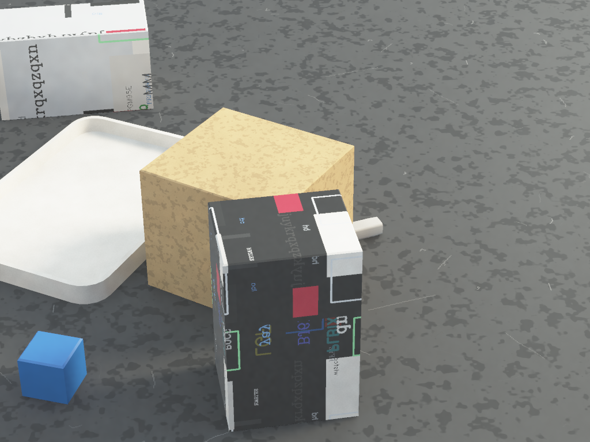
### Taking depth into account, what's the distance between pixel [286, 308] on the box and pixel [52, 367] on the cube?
roughly 15.2 centimetres

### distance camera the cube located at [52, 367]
roughly 82.8 centimetres

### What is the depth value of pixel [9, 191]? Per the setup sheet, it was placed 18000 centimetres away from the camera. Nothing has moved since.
I think there's been a mix-up: it looks like 103.7 centimetres, not 18000 centimetres.

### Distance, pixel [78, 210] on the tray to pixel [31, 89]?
roughly 15.3 centimetres

